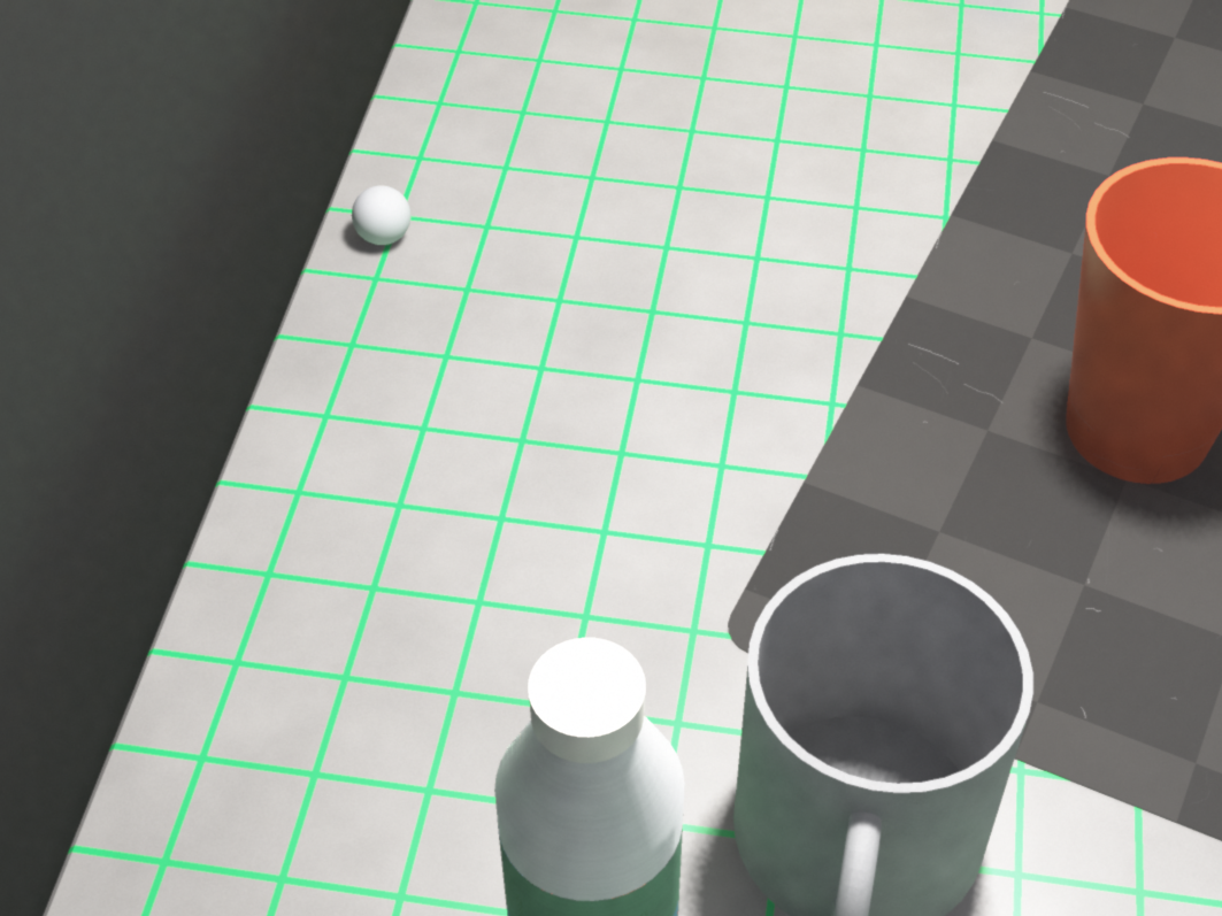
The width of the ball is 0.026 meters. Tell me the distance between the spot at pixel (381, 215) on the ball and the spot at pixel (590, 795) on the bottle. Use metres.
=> 0.404
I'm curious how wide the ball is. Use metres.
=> 0.026
